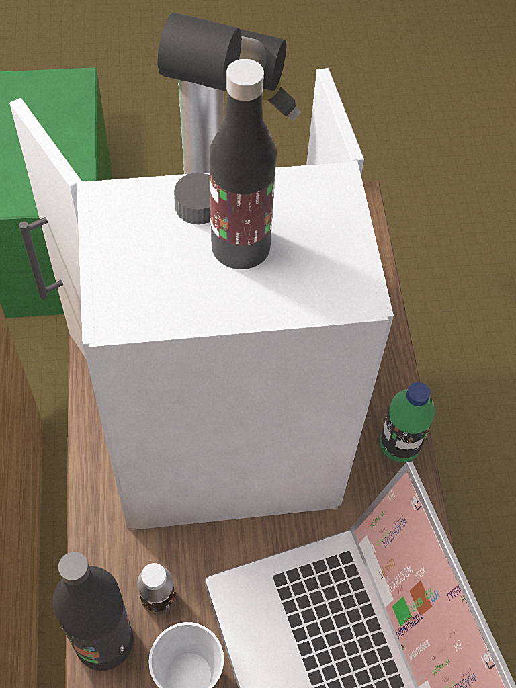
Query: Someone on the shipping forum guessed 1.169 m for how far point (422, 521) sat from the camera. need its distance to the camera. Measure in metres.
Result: About 1.157 m
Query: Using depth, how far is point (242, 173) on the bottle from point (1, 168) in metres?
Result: About 1.528 m
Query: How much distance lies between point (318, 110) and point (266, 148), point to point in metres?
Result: About 0.328 m
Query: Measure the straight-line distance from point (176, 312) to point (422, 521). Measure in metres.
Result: About 0.432 m
